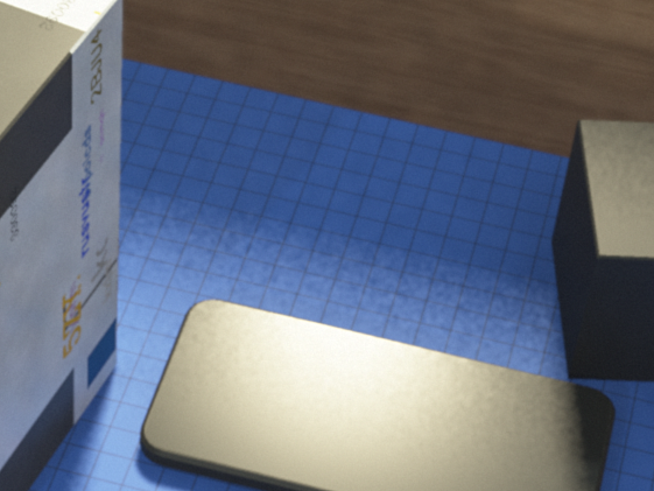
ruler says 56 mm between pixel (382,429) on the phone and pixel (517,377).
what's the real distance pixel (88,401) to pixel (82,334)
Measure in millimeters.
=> 41
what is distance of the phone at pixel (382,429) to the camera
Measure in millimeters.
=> 778
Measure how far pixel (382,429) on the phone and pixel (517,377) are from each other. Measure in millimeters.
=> 56
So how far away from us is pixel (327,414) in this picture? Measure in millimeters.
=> 781
